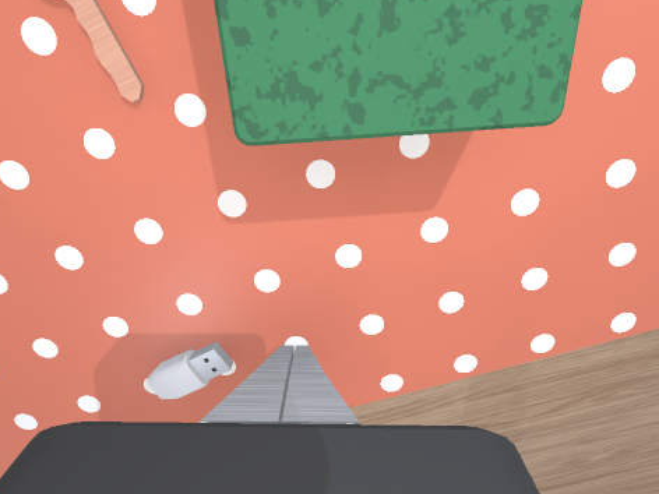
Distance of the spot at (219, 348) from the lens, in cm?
13.9 centimetres
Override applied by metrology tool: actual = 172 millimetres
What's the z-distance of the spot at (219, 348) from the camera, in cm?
17.2 centimetres
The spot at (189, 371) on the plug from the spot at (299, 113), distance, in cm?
13.7 centimetres
